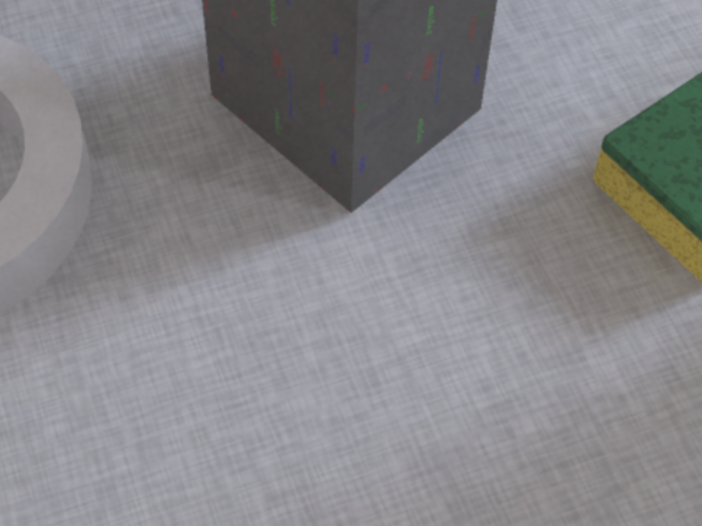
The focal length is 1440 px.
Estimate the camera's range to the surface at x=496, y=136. 51.5cm.
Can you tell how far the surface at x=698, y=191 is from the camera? 47.3cm.
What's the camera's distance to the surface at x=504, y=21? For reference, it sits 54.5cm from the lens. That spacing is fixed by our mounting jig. 54.5cm.
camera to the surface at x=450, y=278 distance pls 48.3cm.
